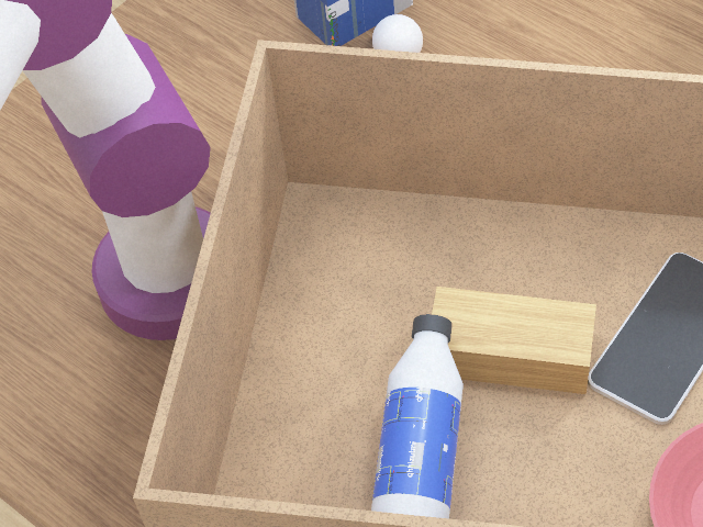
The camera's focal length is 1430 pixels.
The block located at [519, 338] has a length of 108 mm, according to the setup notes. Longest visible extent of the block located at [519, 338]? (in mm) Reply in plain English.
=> That's given as 108 mm.
